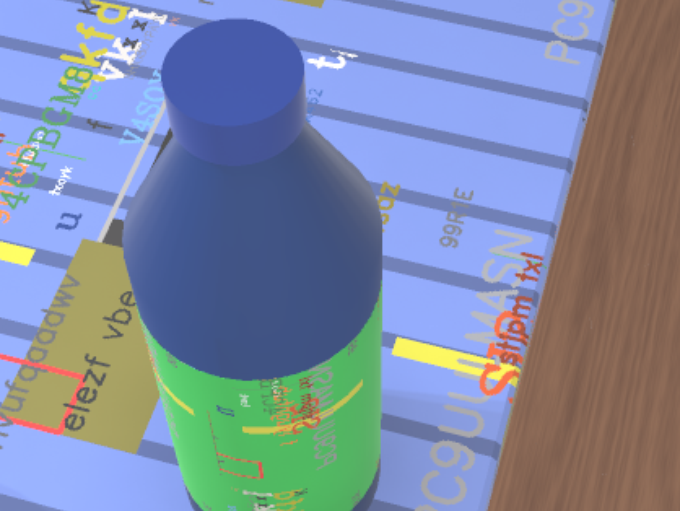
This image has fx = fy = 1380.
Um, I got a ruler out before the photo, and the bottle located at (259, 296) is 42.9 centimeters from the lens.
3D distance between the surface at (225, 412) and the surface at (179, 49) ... 13.8 centimeters
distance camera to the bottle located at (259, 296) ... 42.9 centimeters
